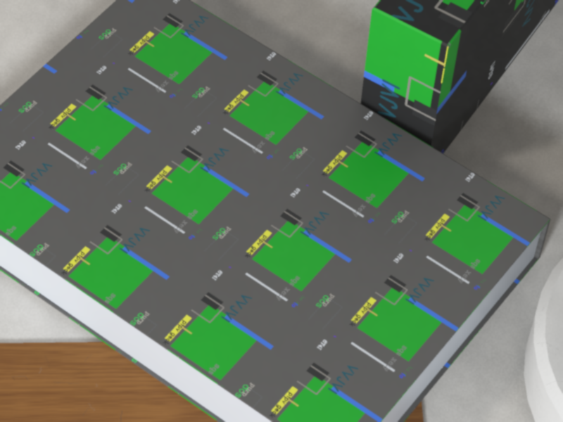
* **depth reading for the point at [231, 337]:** 30 inches
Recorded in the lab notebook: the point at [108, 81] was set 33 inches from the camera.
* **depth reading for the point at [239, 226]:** 31 inches
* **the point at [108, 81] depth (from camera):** 33 inches
